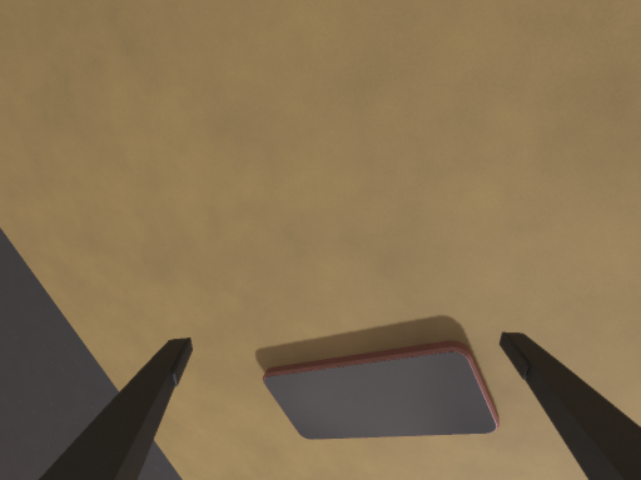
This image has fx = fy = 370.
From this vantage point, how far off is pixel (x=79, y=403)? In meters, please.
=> The depth is 1.924 m.
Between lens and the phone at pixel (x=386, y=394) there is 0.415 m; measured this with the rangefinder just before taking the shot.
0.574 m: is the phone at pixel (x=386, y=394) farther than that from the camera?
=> No.
